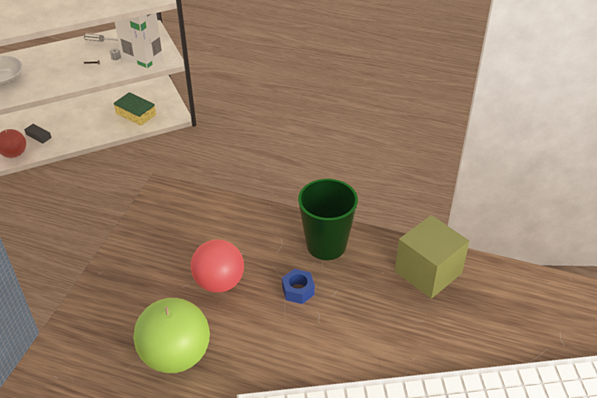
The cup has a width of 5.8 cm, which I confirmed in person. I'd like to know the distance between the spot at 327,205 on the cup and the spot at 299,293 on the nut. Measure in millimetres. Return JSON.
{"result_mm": 117}

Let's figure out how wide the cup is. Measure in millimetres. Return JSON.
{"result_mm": 58}

